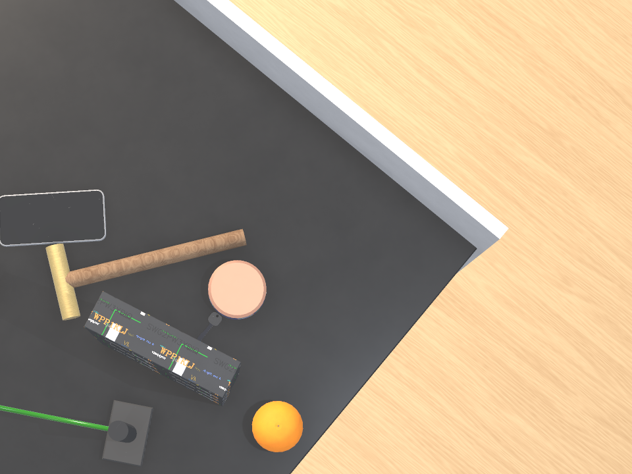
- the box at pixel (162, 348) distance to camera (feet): 6.6
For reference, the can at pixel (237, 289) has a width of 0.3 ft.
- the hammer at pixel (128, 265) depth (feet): 8.2
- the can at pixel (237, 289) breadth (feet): 0.3
